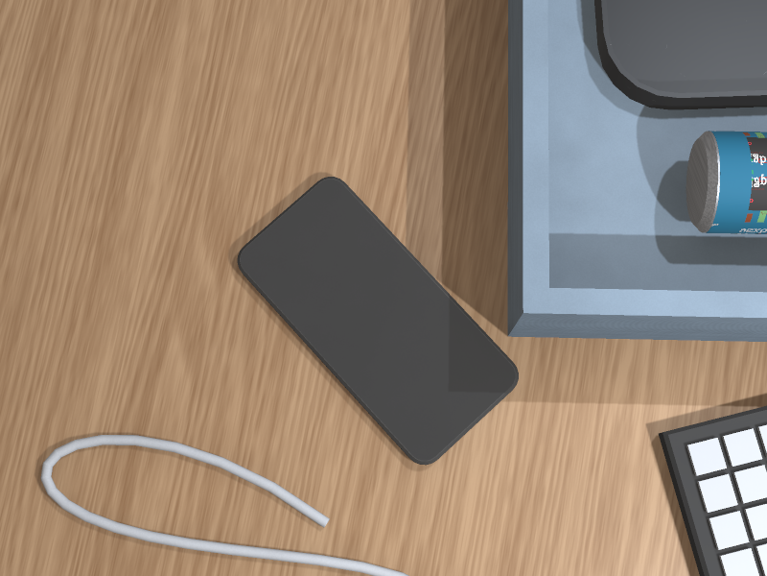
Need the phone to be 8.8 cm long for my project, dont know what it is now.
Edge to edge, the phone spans 7.4 cm.
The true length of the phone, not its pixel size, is 15.3 cm.
